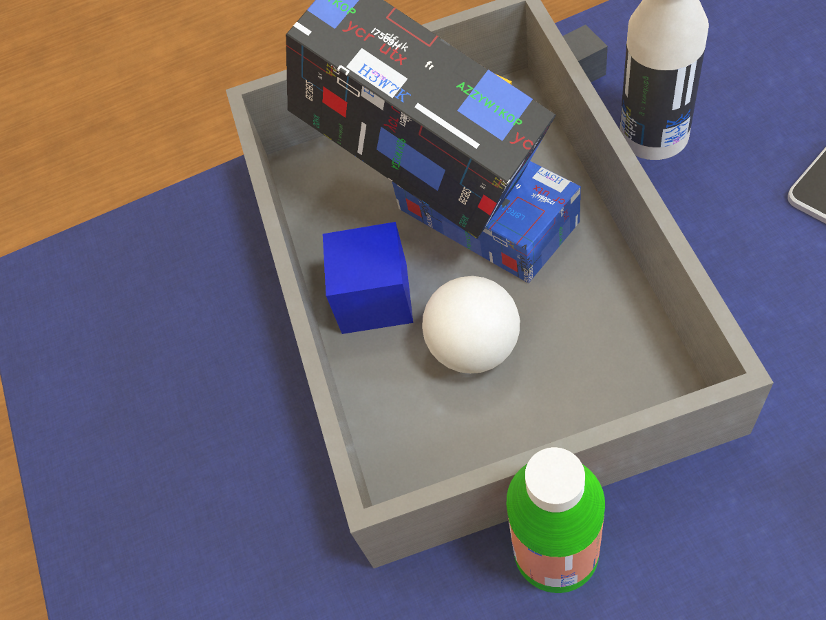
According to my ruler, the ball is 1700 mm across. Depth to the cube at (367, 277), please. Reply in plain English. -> Roughly 625 mm.
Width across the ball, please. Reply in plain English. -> About 64 mm, going by the photo. Is 1700 mm a typo?
